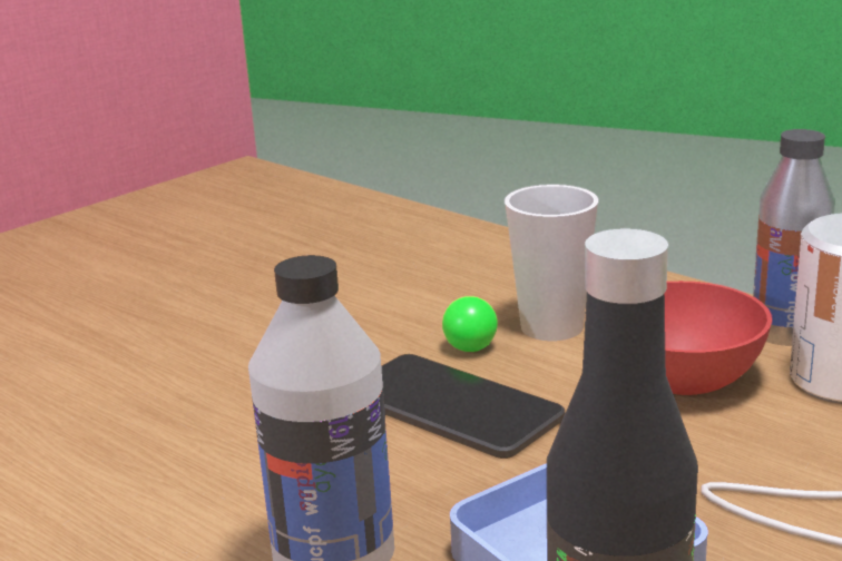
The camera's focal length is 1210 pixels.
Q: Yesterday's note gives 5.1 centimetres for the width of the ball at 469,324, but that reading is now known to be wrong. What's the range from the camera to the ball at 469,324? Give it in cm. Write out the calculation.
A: Real span ≈ 3.8 cm
Edges: (442, 323), (496, 323)
Span in pixels = 496 - 442 = 54 px
Depth = focal length · real span / span in pixels = 1210 · 3.8 / 54 = 85.1 cm
